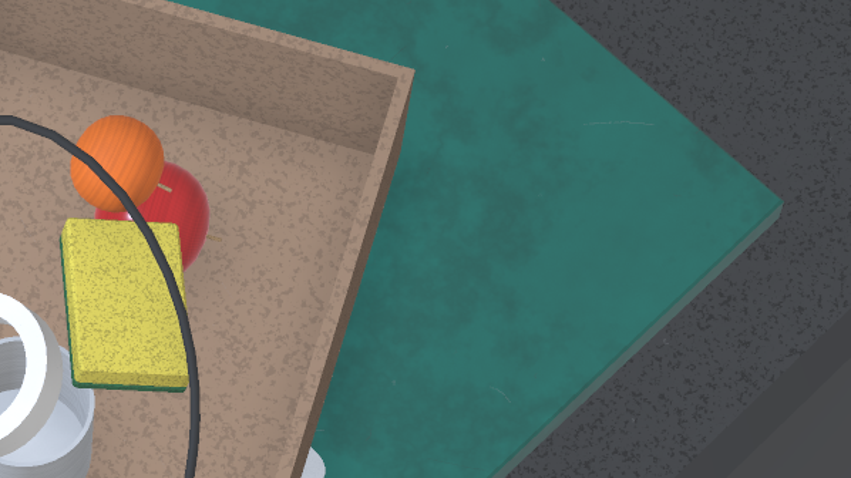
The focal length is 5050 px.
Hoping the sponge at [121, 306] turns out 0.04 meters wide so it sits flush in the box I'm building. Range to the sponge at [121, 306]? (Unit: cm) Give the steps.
Actual size ≈ 7.0 cm
Opposite edges: (65, 310), (171, 301)
Size in the image = √((171 − 65)² + (310 − 301)²) = 106 px
Depth = focal length × actual size ÷ size in the image = 5050 × 7.0 ÷ 106 = 333.5 cm
